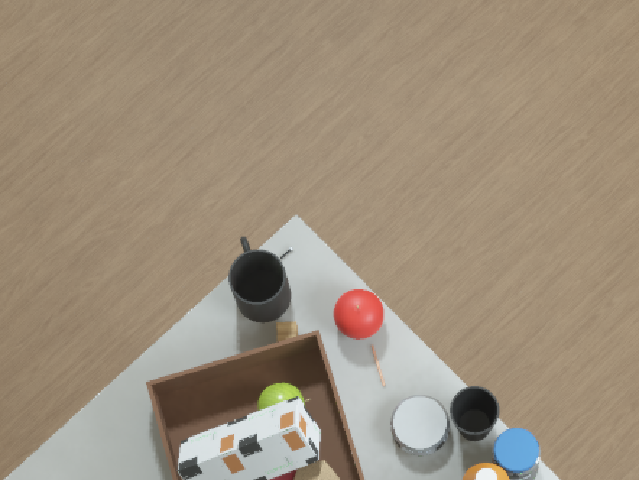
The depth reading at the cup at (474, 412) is 3.2 metres.
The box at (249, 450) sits 3 metres from the camera.
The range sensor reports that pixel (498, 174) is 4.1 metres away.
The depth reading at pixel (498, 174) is 4.1 metres.
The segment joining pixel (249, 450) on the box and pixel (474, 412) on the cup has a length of 0.4 metres.
